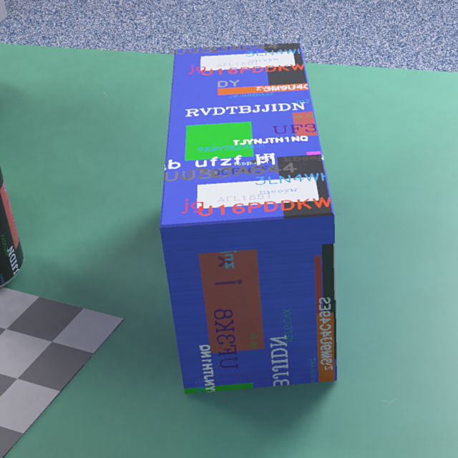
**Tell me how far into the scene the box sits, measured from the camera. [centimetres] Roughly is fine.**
35 centimeters

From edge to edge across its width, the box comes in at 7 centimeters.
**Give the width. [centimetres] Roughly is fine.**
7 centimeters

